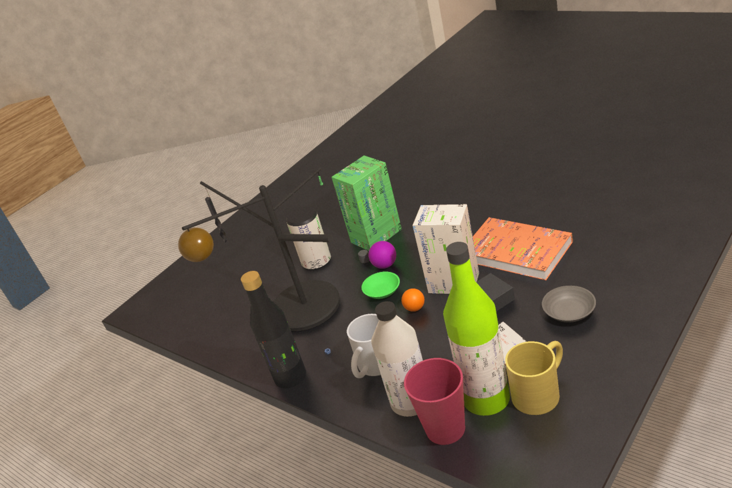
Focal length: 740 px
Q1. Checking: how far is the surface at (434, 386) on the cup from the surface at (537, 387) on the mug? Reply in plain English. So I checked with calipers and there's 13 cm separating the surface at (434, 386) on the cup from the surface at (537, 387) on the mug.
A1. The segment joining the surface at (434, 386) on the cup and the surface at (537, 387) on the mug has a length of 13 cm.

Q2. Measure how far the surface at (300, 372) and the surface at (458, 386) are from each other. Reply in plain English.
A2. Going straight from the surface at (300, 372) to the surface at (458, 386) covers 28.6 cm.

